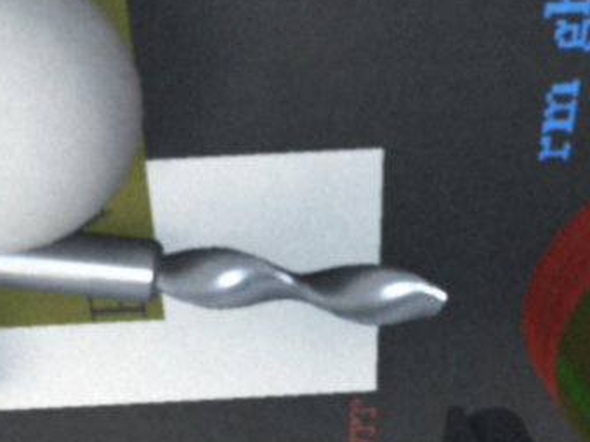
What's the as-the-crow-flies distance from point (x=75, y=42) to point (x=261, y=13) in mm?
37 millimetres
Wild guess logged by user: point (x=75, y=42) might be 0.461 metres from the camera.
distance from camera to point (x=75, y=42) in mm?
78 millimetres
